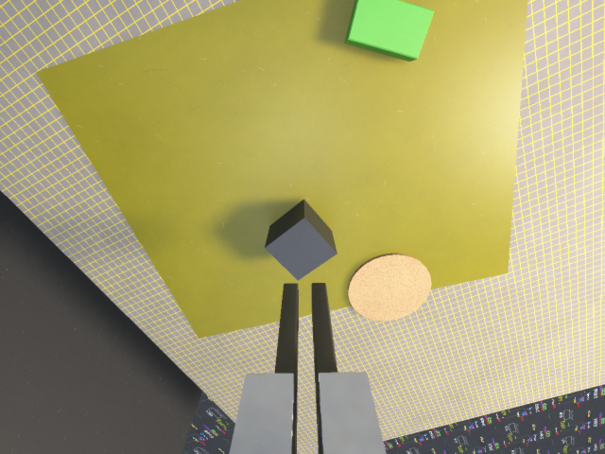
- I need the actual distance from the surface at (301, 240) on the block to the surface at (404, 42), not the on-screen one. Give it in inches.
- 6.6 inches or so.
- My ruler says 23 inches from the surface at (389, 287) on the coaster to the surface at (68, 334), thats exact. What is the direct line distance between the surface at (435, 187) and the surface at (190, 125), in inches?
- I get 9.2 inches.
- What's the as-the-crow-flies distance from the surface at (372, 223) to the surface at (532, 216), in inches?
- Straight line: 6.5 inches.
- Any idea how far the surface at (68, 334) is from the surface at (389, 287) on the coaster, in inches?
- It comes to 23 inches.
